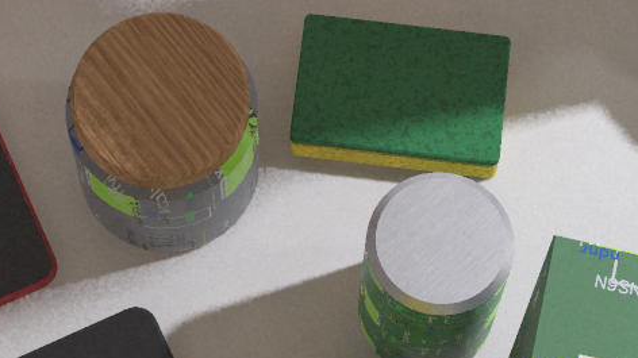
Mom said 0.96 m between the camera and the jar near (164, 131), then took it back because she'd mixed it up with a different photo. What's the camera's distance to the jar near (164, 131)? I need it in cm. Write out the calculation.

Actual size ≈ 8.7 cm
Edge pixels: (69, 134), (257, 130)
Apparent size = √((257 - 69)² + (134 - 130)²) = 188 px
Focal length ≈ 2470 px
Distance from the camera = focal length × actual size / apparent size = 2470 × 8.7 / 188 = 114.3 cm
